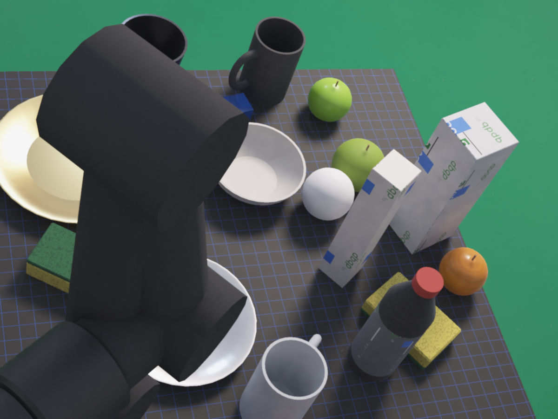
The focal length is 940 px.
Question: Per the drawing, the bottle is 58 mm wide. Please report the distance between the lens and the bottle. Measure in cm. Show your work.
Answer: Real size ~ 5.8 cm (your figure)
Opposite edges: (376, 307), (419, 339)
Apparent size = sqrt((419 - 376)**2 + (339 - 307)**2) = 54 px
Depth = focal length * real size / apparent size = 940 * 5.8 / 54 = 101.0 cm
